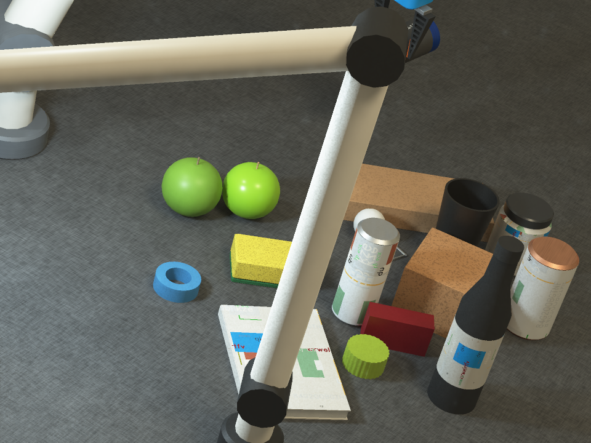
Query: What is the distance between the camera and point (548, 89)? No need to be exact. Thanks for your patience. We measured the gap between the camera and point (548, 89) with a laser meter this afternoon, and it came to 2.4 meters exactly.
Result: 2.4 meters
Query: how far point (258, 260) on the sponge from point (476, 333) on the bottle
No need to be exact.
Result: 0.3 meters
